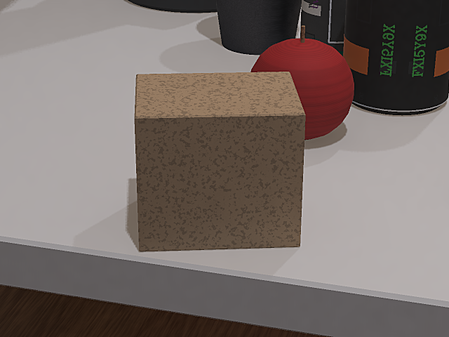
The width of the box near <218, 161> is 81 mm.
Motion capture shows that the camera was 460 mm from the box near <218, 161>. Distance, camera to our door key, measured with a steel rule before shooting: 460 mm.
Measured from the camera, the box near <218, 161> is 460 mm away.
